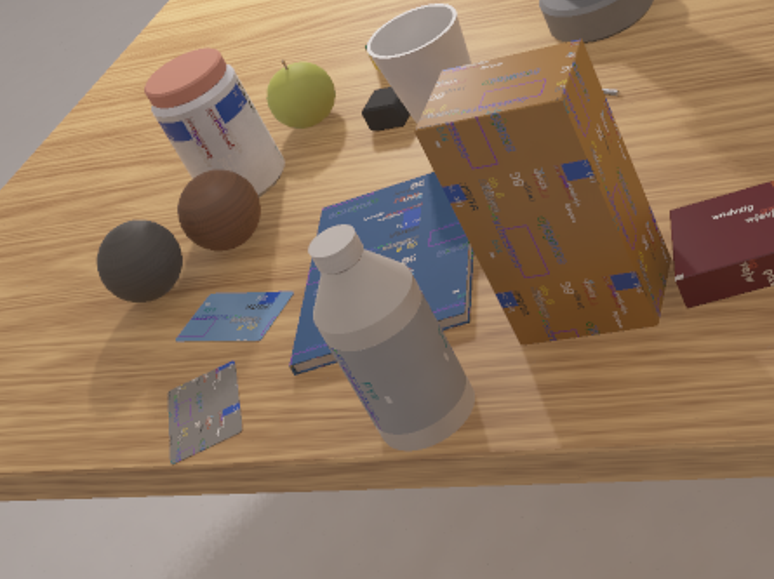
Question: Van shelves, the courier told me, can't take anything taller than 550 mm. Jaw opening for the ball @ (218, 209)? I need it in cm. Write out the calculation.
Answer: Depth ≈ 116.1 cm
Opposite edges: (178, 210), (260, 210)
Span in pixels = 260 - 178 = 82 px
Focal length ≈ 1440 px
Physical span = depth · span in pixels / focal length = 116.1 · 82 / 1440 = 6.6 cm
